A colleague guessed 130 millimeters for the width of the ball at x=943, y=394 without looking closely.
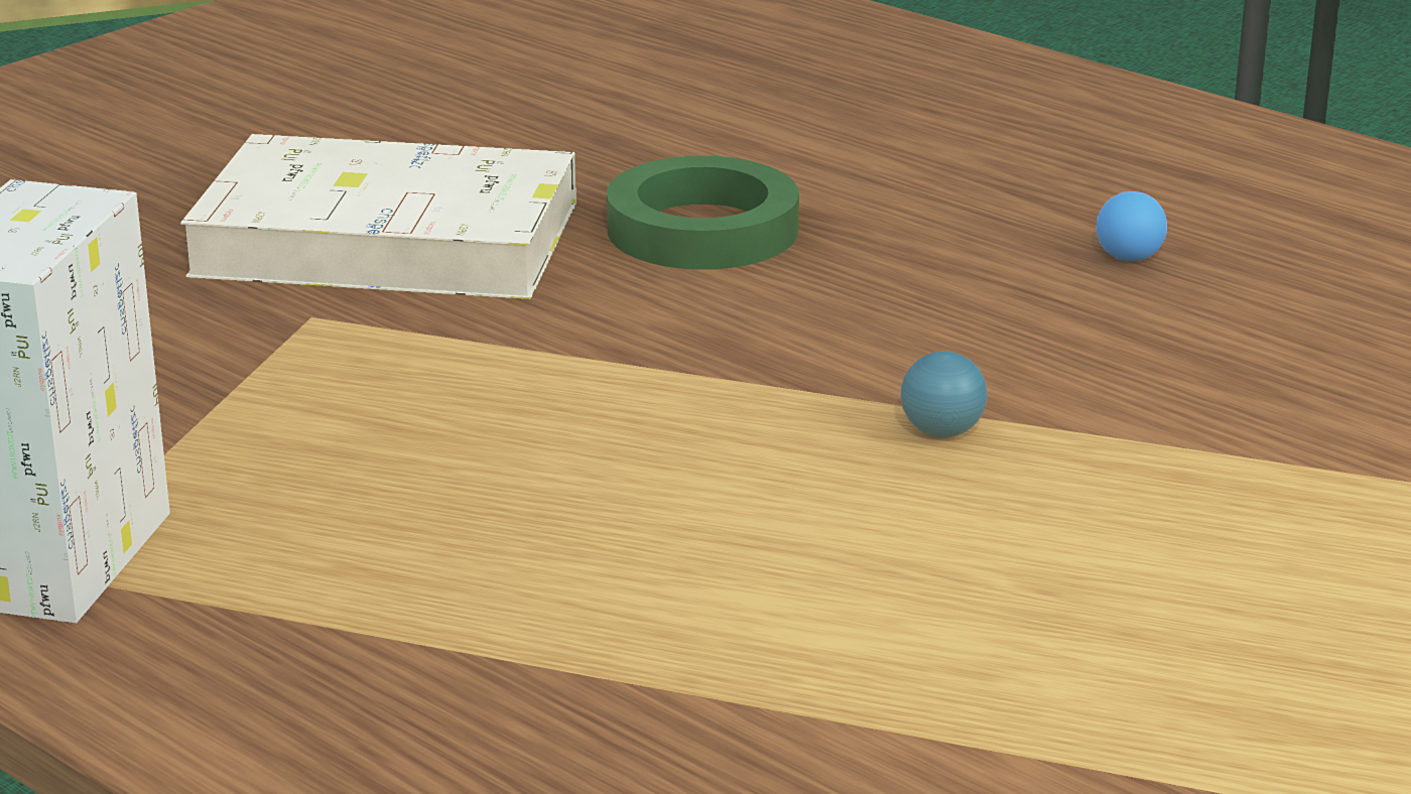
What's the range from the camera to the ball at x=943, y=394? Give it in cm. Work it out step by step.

Physical size ≈ 4.2 cm
Endpoints: (913, 424), (974, 364)
Apparent size = sqrt((974 - 913)^2 + (424 - 364)^2) = 86 px
Focal length ≈ 2630 px
Depth = focal length * physical size / apparent size = 2630 * 4.2 / 86 = 128.4 cm
